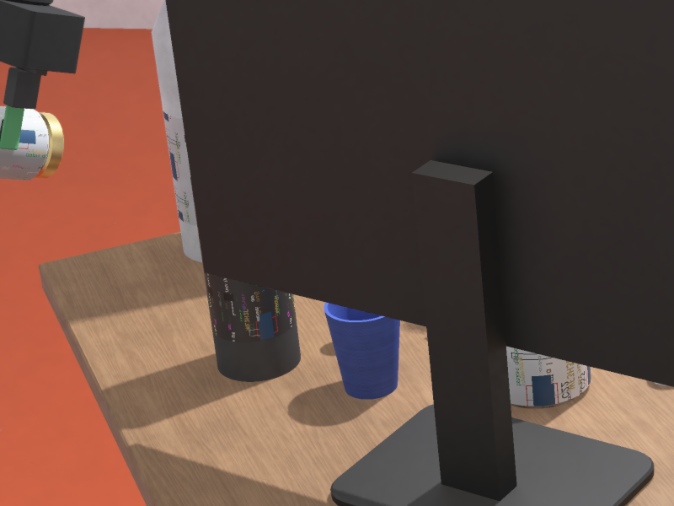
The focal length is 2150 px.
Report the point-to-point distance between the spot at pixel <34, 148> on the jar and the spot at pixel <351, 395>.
0.35 meters
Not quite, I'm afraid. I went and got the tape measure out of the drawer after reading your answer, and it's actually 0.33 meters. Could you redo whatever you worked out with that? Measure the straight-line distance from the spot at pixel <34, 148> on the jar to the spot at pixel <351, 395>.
0.33 meters
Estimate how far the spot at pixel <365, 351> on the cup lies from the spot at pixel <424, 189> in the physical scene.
0.27 meters
